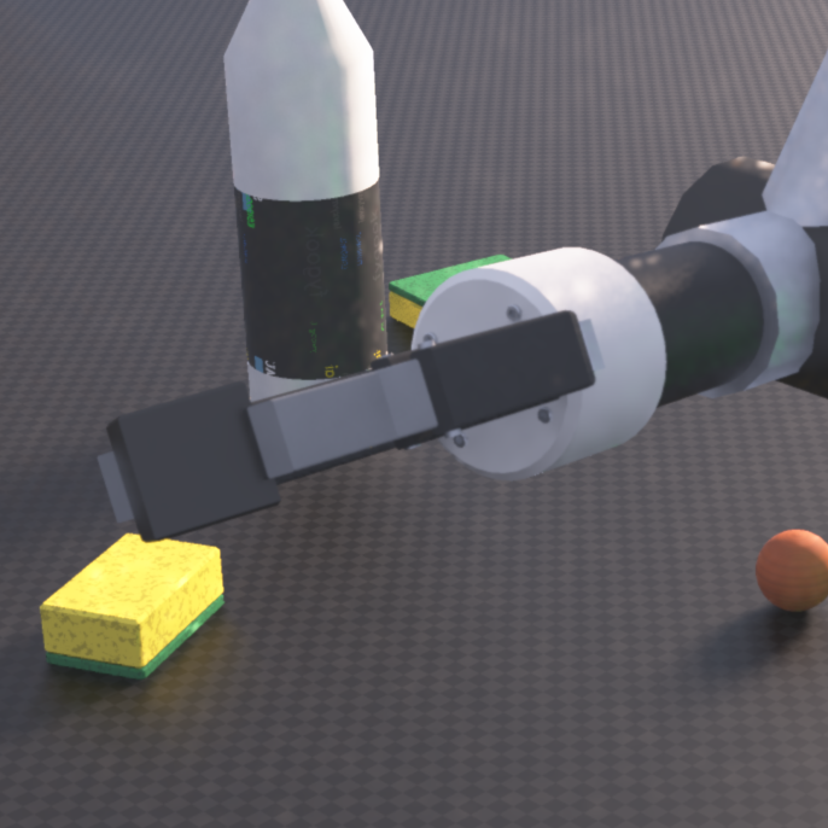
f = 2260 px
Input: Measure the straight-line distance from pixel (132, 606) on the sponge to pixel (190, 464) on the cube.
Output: ~596 mm
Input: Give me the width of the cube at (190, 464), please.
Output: ~35 mm
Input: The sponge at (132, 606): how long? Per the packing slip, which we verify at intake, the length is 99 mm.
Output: 99 mm
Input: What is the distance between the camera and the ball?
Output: ~1176 mm
